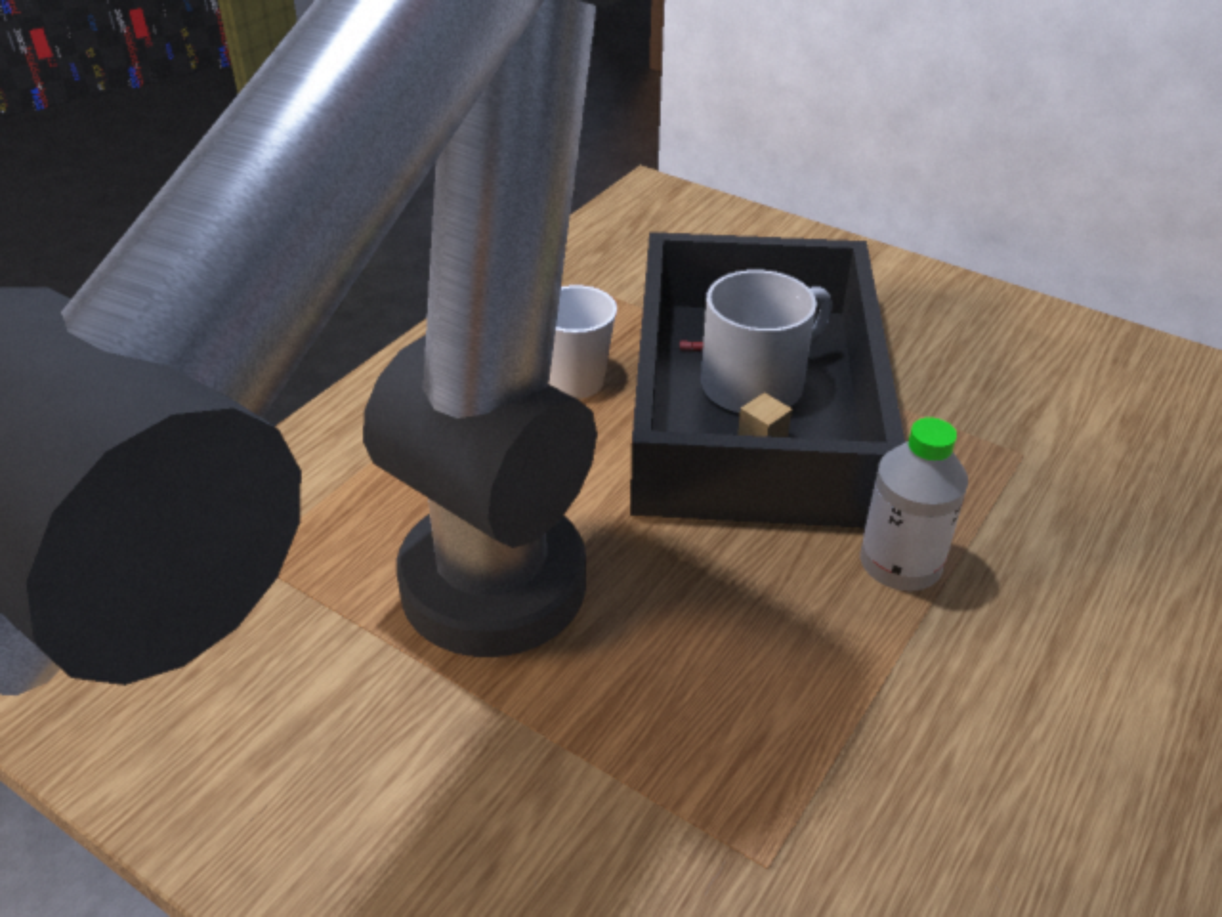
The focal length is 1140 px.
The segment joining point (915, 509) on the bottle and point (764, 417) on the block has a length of 18.2 cm.
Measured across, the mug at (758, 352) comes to 8.4 cm.
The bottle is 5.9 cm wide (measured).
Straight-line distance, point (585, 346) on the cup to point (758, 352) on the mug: 14.4 cm.
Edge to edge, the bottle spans 5.9 cm.
